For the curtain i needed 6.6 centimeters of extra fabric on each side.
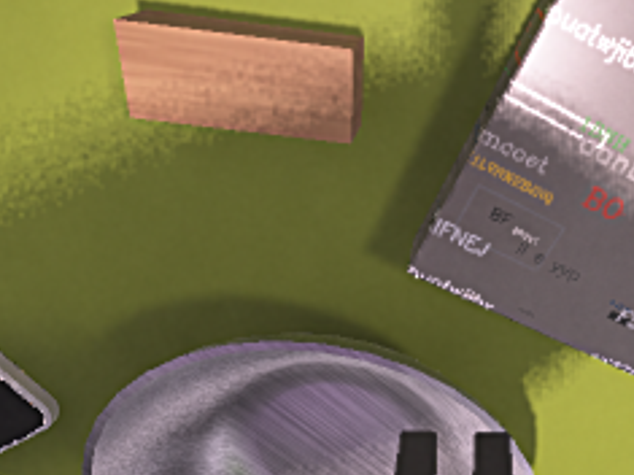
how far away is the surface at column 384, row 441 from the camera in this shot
The camera is separated from the surface at column 384, row 441 by 24.2 centimeters.
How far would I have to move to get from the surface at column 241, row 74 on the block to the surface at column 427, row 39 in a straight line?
Measured in 3D, the distance from the surface at column 241, row 74 on the block to the surface at column 427, row 39 is 5.1 centimeters.
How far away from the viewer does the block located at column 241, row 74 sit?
The distance from the camera to the block located at column 241, row 74 is 17.6 centimeters.
